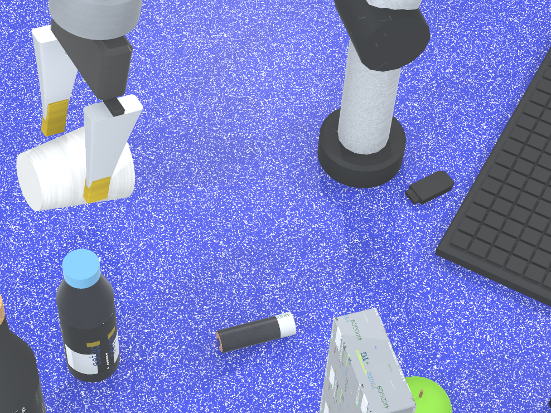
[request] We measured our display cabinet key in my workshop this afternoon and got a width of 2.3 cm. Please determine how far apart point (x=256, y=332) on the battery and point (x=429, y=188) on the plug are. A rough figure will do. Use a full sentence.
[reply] A straight line from point (x=256, y=332) on the battery to point (x=429, y=188) on the plug would be 25 cm long.
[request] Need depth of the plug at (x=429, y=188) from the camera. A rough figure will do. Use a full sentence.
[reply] Measured from the camera, the plug at (x=429, y=188) is 131 cm away.
